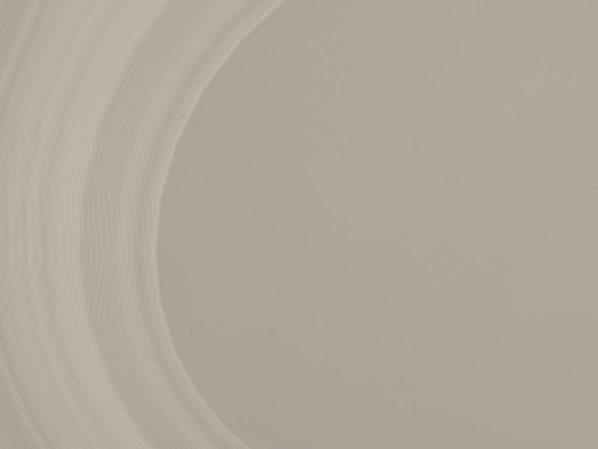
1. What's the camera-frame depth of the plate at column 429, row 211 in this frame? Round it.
20 cm
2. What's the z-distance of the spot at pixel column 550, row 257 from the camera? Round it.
20 cm
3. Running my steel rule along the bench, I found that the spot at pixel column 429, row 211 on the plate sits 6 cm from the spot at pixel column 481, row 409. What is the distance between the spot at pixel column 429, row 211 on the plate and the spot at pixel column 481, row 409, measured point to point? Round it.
6 cm
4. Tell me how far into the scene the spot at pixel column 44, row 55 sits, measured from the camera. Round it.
17 cm
